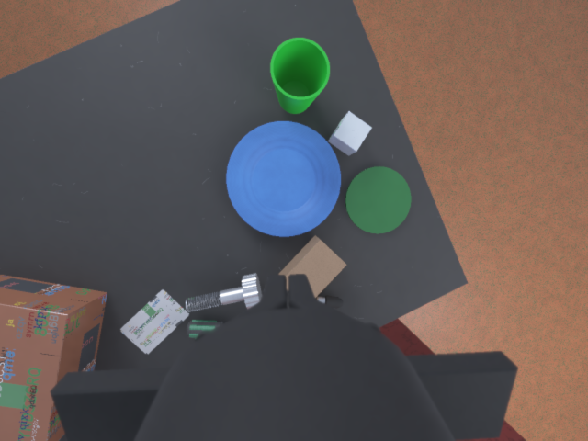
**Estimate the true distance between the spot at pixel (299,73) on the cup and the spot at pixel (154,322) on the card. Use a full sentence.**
The Euclidean distance from the spot at pixel (299,73) on the cup to the spot at pixel (154,322) on the card measures 40.3 cm.

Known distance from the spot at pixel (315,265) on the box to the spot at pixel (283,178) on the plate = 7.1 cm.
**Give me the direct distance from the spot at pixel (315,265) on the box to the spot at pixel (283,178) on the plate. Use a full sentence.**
The Euclidean distance from the spot at pixel (315,265) on the box to the spot at pixel (283,178) on the plate measures 7.1 cm.

